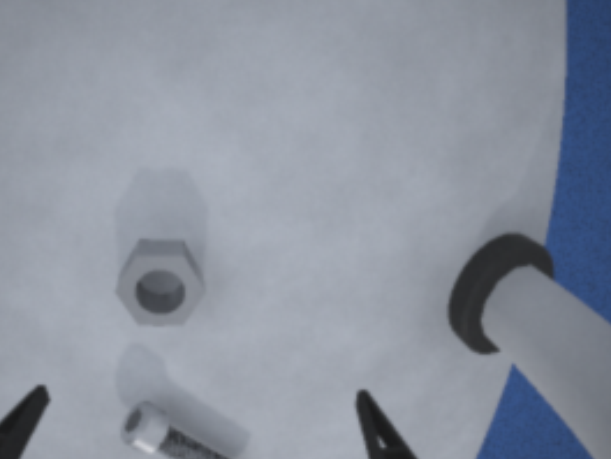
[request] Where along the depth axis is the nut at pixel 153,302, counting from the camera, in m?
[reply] 0.2 metres
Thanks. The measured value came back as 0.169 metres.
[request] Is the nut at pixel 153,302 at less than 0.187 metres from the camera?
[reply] yes
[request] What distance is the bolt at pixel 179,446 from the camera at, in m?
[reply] 0.19 metres
